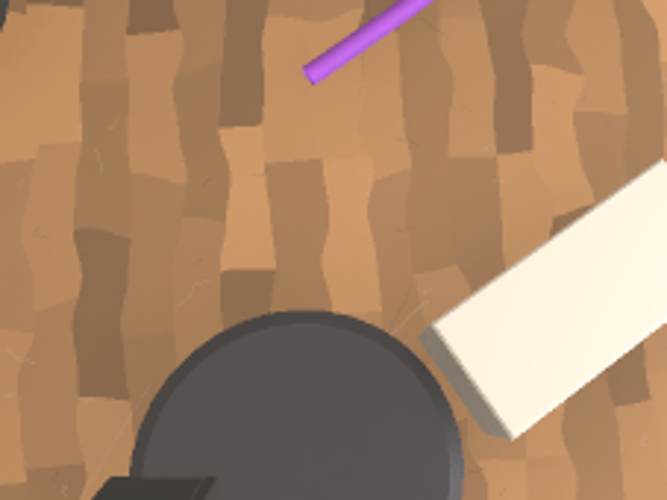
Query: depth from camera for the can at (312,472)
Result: about 24.8 centimeters
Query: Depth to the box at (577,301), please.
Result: about 23.7 centimeters
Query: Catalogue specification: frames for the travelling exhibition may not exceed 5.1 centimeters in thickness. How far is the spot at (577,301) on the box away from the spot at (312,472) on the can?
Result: about 8 centimeters
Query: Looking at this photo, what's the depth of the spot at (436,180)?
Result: about 29.5 centimeters
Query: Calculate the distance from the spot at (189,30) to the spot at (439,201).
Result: about 9.5 centimeters
